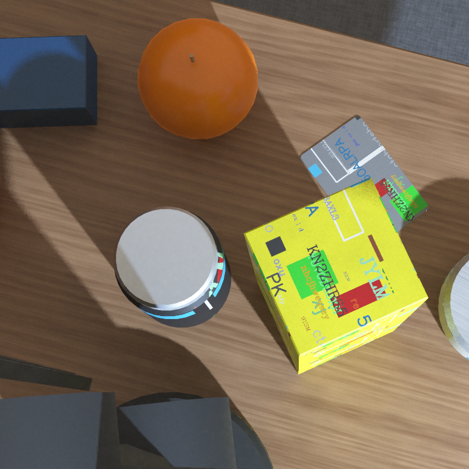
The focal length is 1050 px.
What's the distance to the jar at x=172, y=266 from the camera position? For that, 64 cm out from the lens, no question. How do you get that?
Depth ≈ 64.0 cm, as given
No estimate is needed, so the answer is 64.0 cm.
